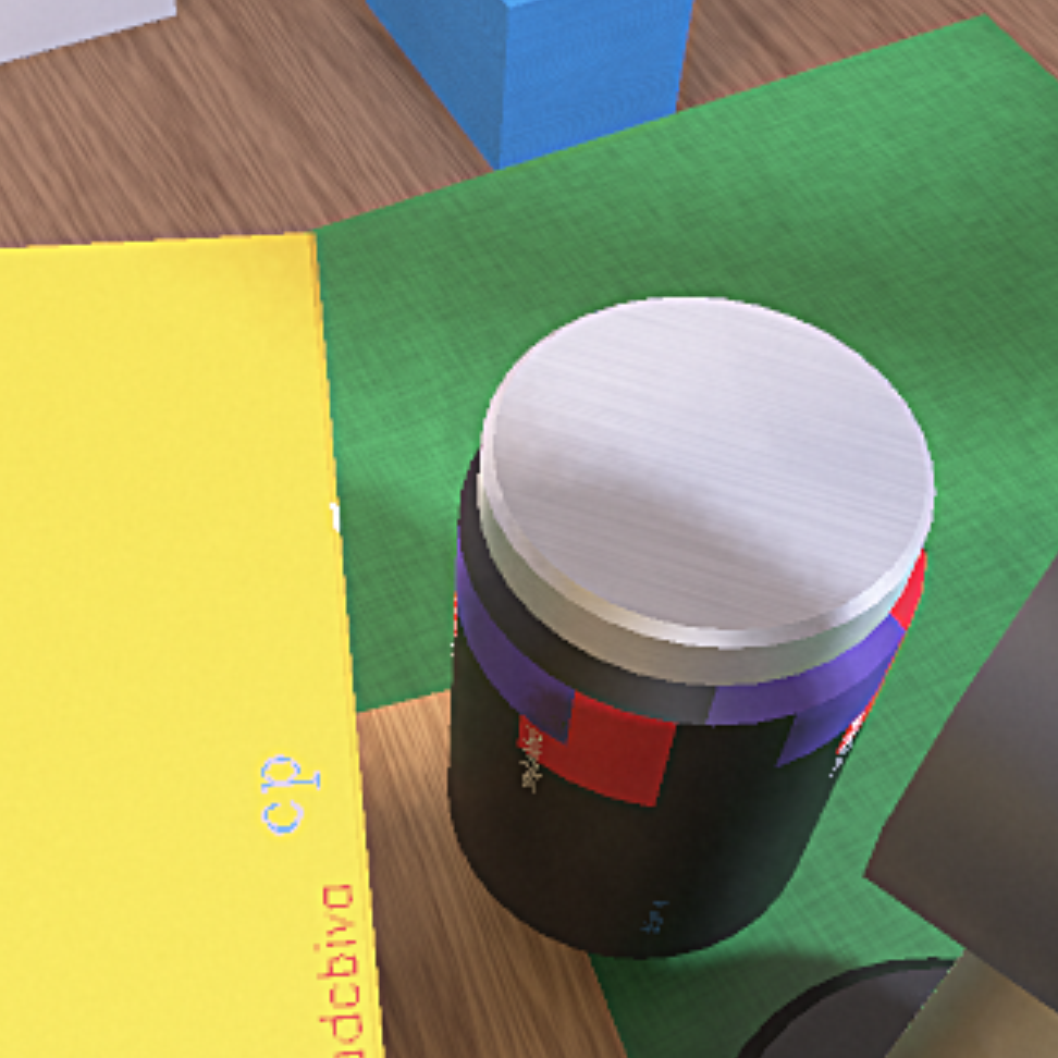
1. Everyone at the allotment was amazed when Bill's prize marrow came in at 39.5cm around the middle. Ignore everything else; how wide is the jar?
7.6cm
